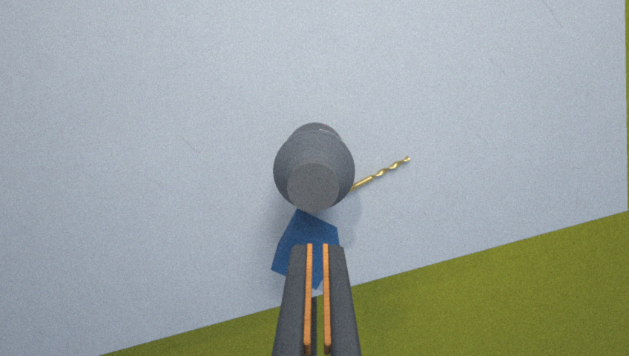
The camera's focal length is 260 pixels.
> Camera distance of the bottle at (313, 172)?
5.8 inches
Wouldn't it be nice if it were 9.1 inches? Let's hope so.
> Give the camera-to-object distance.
5.8 inches
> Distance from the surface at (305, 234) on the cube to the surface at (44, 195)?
11.3 inches
